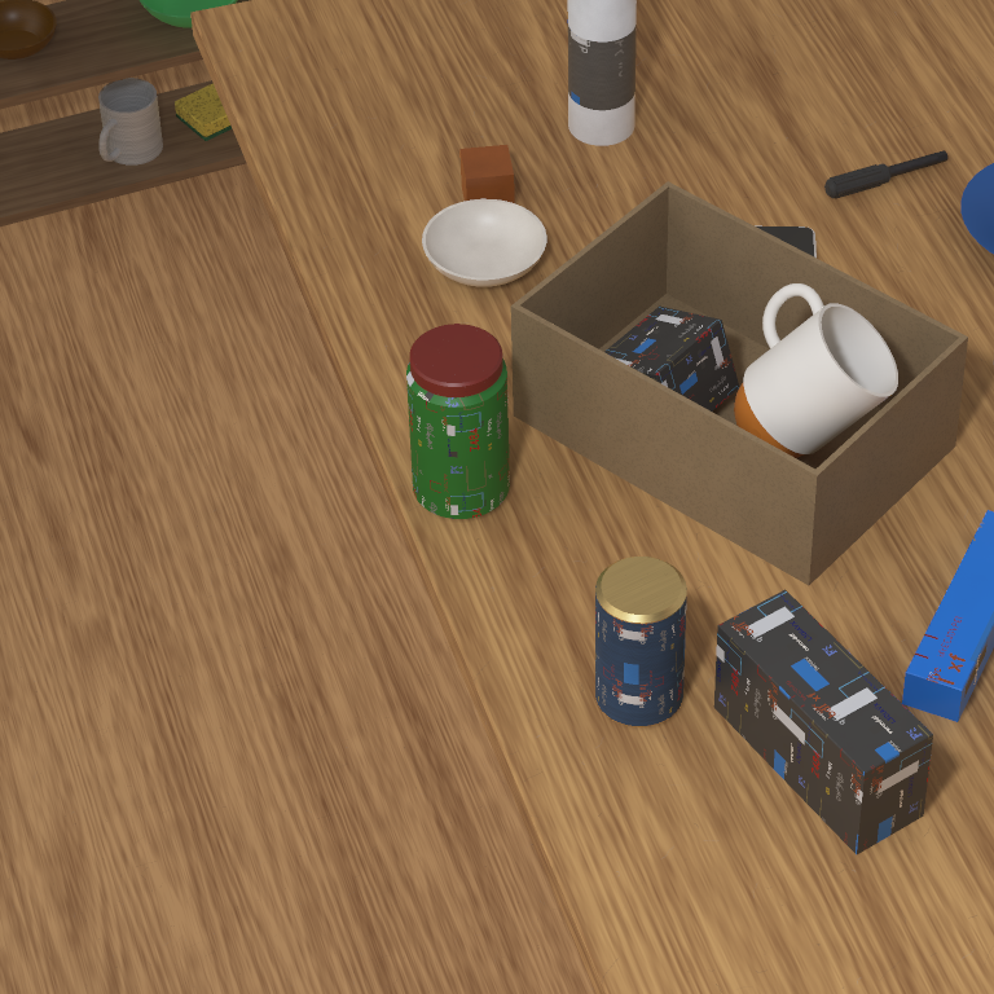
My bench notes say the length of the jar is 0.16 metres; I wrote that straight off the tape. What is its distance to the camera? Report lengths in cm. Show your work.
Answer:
Actual span ~ 16.0 cm, as given
Edge pixels: (455, 324), (461, 518)
Span in pixels = sqrt((461 - 455)**2 + (518 - 324)**2) = 194 px
Focal length ~ 3120 px
Depth = focal length * actual span / span in pixels = 3120 * 16.0 / 194 = 257.3 cm
